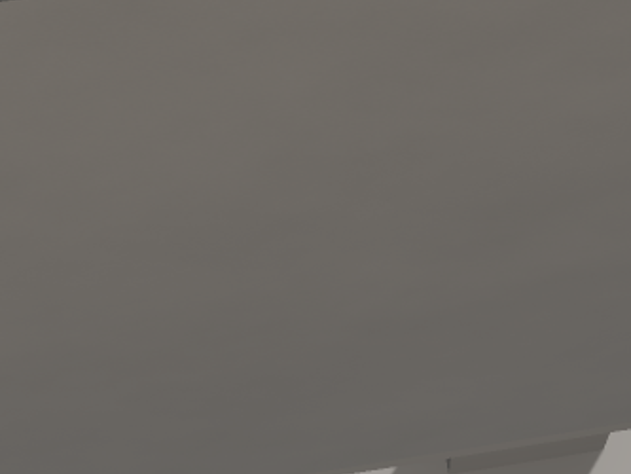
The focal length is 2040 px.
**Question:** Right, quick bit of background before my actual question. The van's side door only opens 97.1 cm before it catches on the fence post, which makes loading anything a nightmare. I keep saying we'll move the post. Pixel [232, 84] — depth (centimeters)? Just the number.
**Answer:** 36.6

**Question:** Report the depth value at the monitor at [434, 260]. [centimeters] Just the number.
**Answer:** 46.9

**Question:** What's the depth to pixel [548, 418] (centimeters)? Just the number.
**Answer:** 61.7

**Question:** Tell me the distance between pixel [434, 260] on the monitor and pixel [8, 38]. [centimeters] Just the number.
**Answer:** 15.7

